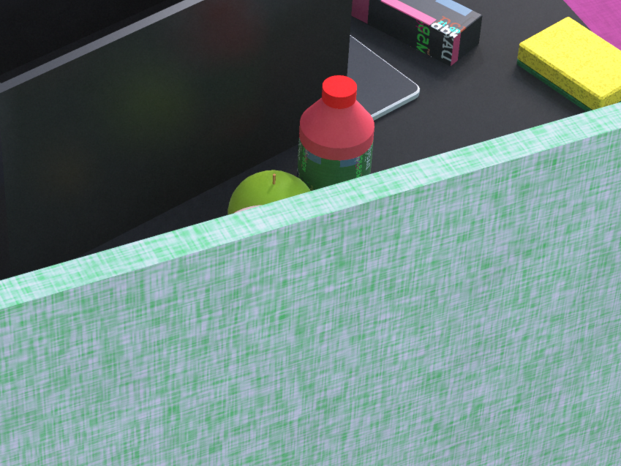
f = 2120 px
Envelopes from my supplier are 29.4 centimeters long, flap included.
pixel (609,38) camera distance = 359.4 centimeters
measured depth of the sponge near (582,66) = 205.6 centimeters
